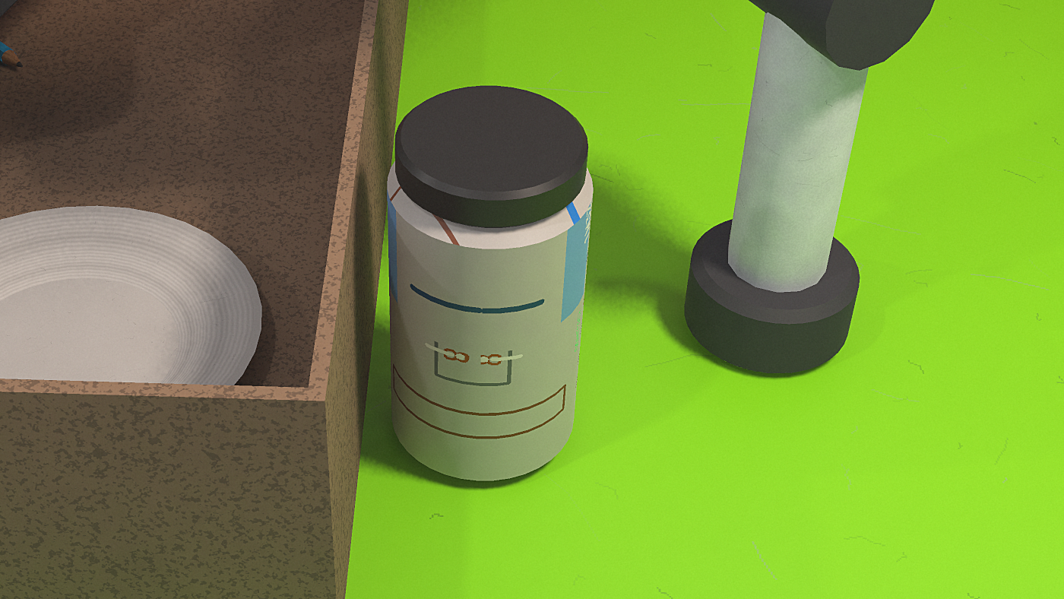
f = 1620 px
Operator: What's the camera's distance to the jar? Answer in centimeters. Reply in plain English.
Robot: The range from the camera to the jar is 54.2 cm.
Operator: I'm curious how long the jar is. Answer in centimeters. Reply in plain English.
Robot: The true length of the jar, not its pixel size, is 14.7 cm.
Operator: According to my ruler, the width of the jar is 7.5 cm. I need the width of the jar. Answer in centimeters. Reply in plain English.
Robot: In reality, the jar is 7.5 cm wide.
